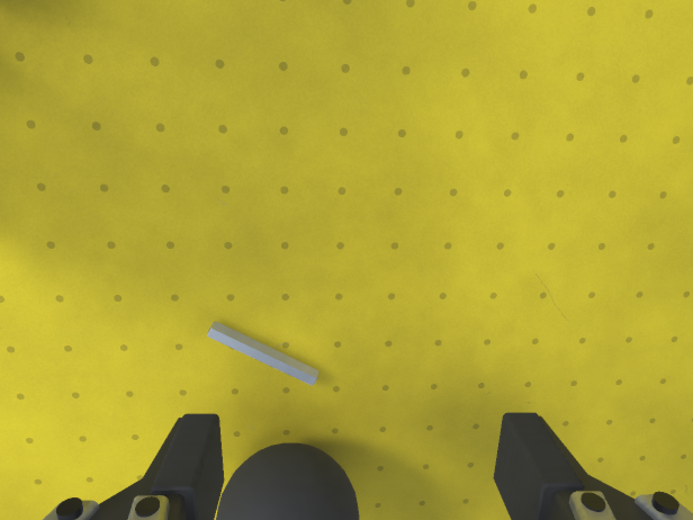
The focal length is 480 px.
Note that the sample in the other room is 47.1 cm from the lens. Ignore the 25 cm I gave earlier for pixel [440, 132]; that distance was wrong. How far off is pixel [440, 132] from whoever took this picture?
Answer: The depth is 18 cm.
